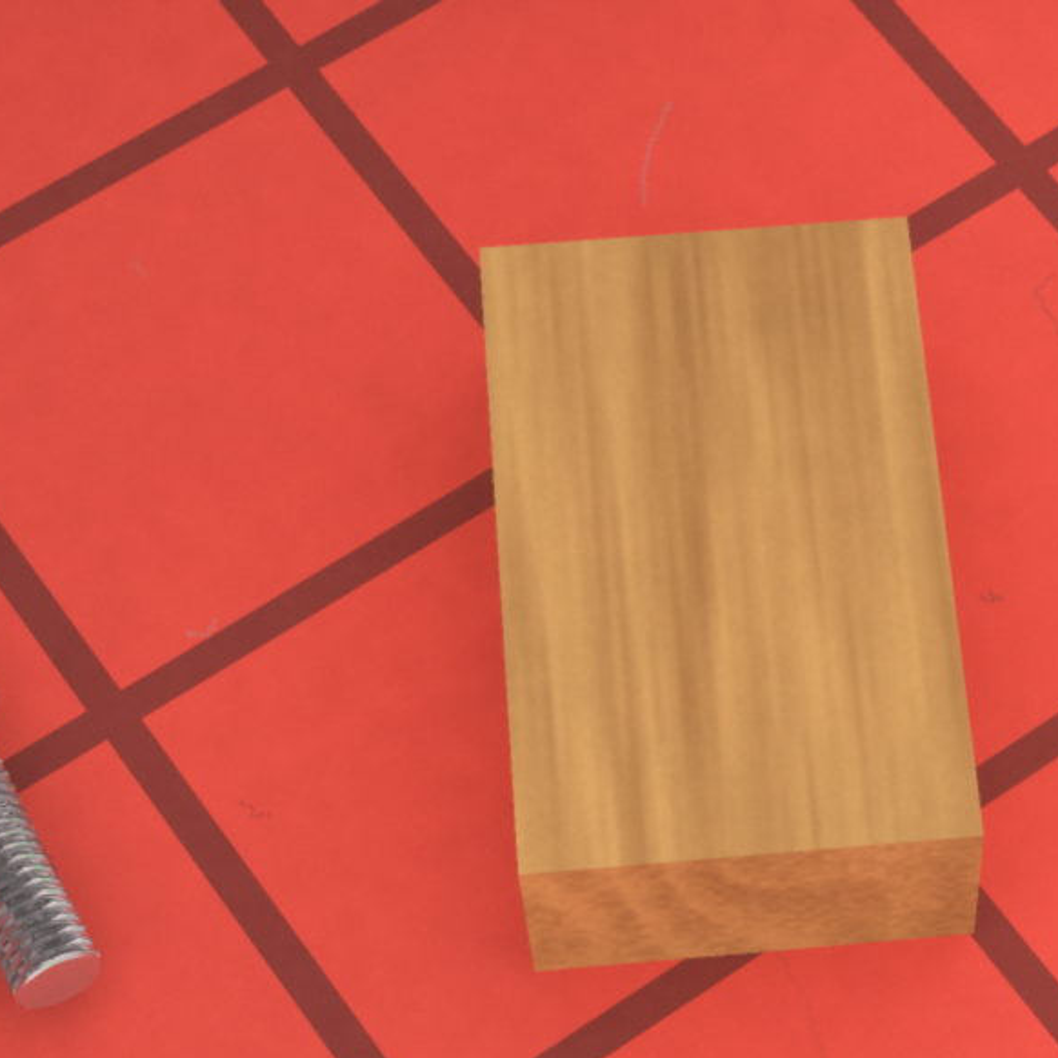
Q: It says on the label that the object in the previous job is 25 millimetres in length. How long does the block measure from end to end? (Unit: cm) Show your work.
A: Distance from the camera ≈ 32.2 cm
Opposite edges: (705, 231), (758, 951)
Apparent span = √((758 - 705)² + (951 - 231)²) = 722 px
Focal length ≈ 3710 px
True span = distance from the camera × apparent span / focal length = 32.2 × 722 / 3710 = 6.3 cm
